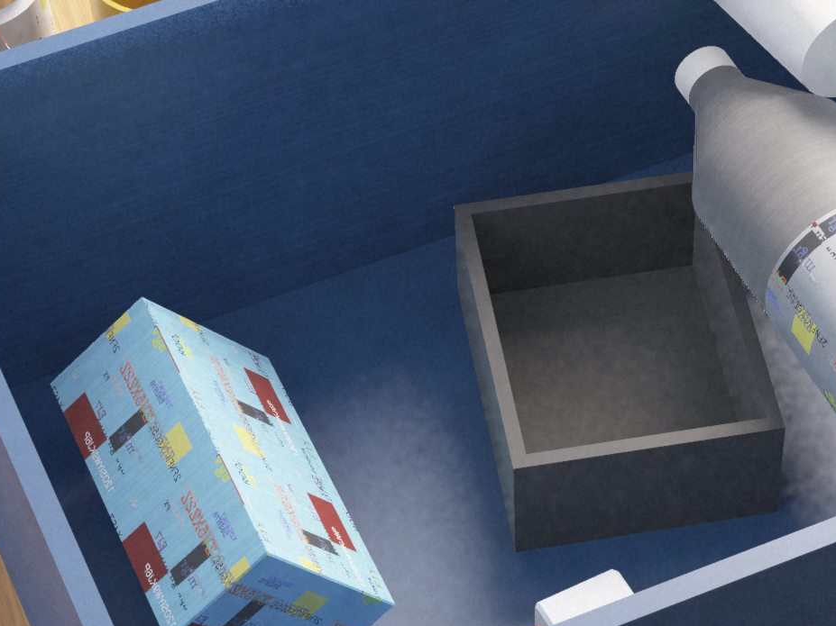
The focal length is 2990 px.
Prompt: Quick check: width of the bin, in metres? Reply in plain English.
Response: I'd put it at 0.14 meters.

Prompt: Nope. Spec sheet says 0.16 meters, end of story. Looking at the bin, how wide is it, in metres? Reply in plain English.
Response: 0.16 meters wide.

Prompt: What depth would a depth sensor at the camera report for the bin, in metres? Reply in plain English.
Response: That's 1.73 meters.

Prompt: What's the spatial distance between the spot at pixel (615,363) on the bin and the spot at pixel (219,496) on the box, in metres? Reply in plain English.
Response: It comes to 0.3 meters.

